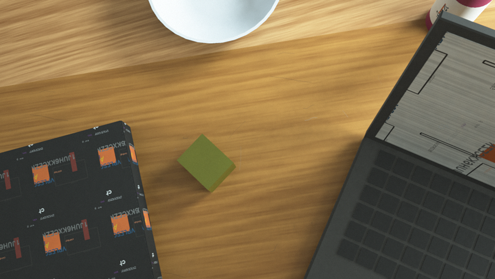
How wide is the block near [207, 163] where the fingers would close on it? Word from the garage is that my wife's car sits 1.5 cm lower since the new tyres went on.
My estimate is 4.7 cm.
